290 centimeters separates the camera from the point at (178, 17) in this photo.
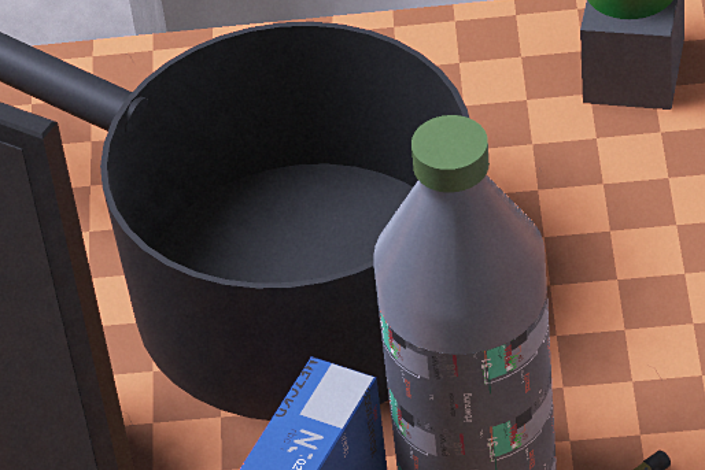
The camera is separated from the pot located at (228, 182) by 143.9 centimeters.
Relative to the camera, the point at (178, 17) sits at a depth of 290 centimeters.
